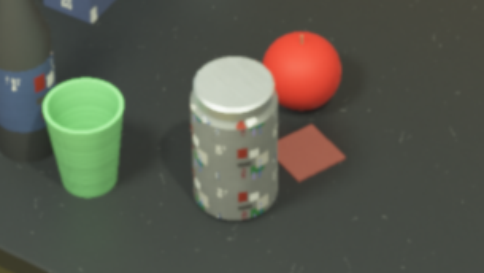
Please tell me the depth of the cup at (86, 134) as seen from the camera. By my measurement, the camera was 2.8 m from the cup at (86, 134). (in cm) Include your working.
Distance from the camera ≈ 280.0 cm (as stated)
So the depth is 280.0 cm.
